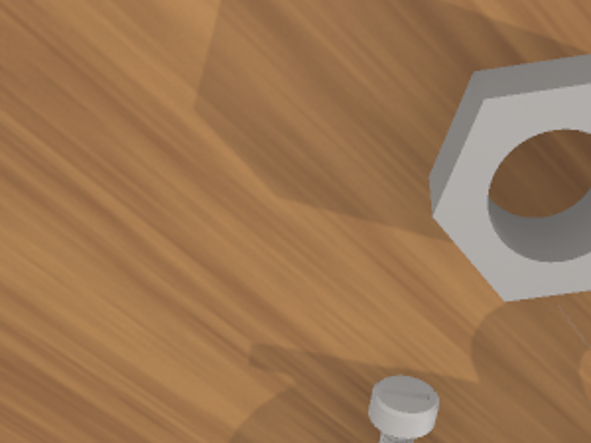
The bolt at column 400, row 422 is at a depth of 15.4 cm.
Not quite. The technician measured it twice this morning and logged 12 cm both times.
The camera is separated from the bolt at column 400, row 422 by 12 cm.
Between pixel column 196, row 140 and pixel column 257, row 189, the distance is 1.1 cm.
